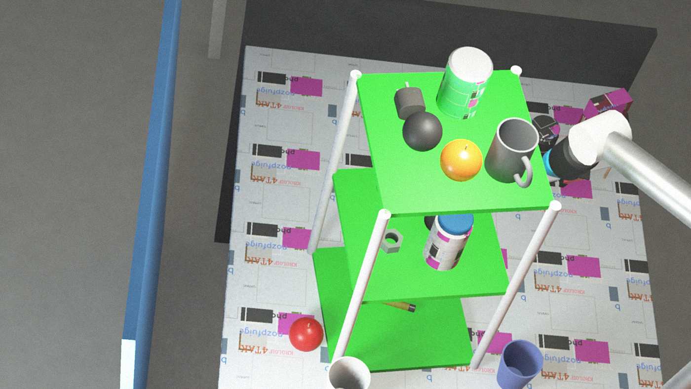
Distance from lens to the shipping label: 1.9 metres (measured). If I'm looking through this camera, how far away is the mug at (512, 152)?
2.11 metres.
